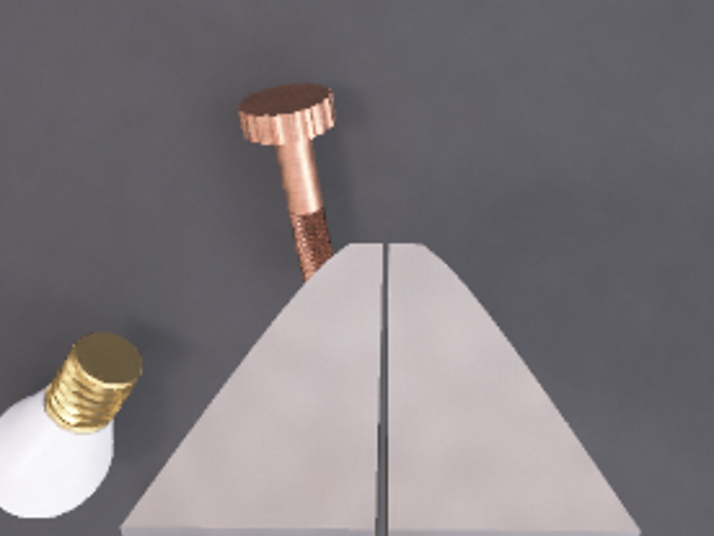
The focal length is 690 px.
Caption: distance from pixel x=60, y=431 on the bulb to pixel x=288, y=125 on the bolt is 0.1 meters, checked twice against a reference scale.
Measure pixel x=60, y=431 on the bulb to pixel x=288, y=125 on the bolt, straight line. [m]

0.1 meters.

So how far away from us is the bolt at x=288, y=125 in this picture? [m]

0.143 meters.

